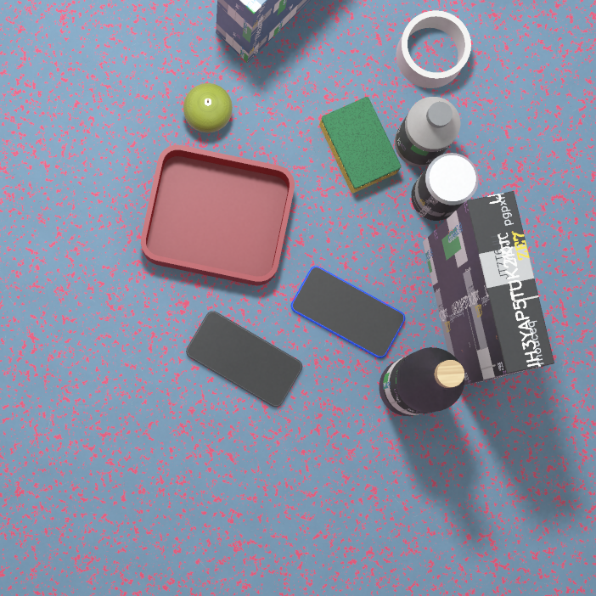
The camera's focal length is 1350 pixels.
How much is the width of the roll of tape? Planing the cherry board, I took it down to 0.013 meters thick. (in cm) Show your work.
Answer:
Depth ≈ 177.6 cm
Opposite edges: (402, 34), (464, 65)
Size in pixels = √((464 − 402)² + (65 − 34)²) = 69 px
Physical size = depth × size in pixels ÷ focal length = 177.6 × 69 ÷ 1350 = 9.1 cm
